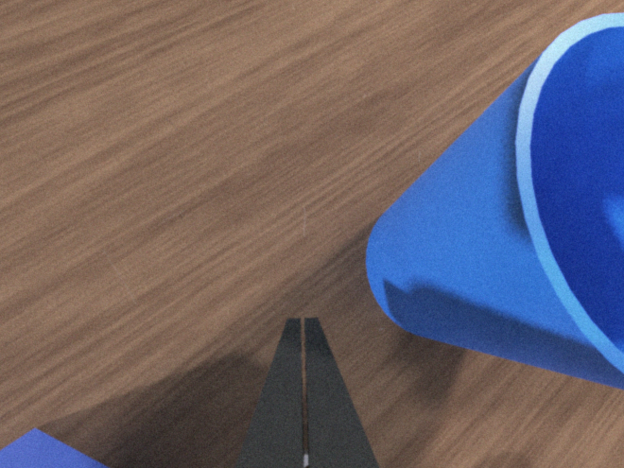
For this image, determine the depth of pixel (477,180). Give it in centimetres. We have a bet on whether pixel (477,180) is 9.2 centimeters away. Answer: 8.9 centimeters
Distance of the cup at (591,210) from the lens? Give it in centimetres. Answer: 14 centimeters
